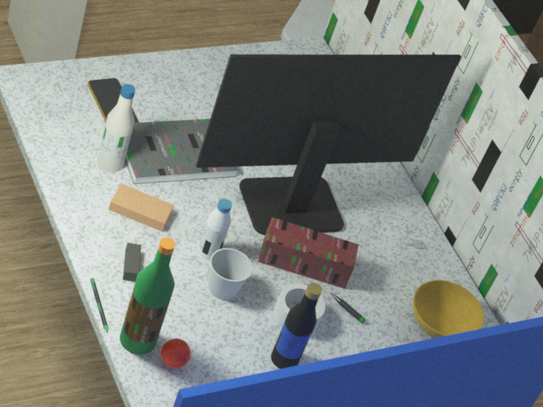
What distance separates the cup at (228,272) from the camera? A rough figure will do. 3.1 metres, roughly.
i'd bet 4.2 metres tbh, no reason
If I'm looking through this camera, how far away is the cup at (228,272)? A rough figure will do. That's 3.1 metres.
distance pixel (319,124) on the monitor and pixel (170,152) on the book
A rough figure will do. Approximately 0.4 metres.
